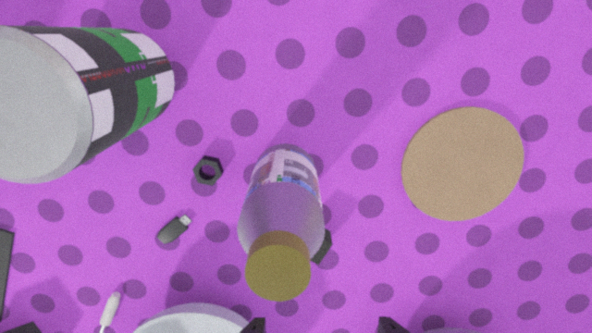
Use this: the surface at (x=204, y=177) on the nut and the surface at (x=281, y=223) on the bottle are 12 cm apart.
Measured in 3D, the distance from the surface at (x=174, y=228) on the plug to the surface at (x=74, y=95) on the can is 16.6 cm.
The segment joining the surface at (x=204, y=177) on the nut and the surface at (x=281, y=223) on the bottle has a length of 12 cm.
